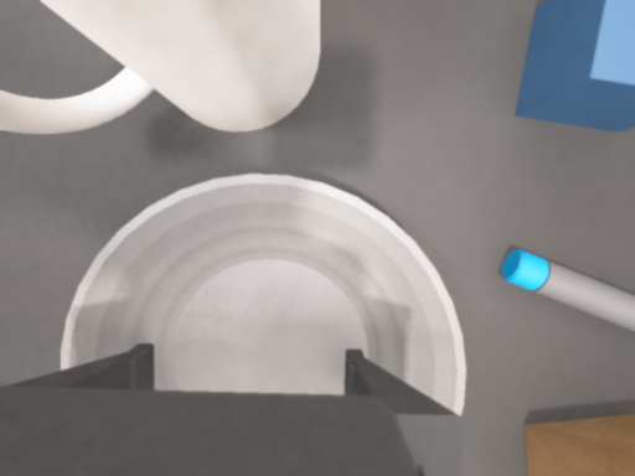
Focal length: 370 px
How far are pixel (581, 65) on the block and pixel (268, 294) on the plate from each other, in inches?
5
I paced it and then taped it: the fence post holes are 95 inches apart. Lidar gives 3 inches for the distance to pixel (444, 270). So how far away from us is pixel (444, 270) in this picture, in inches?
3
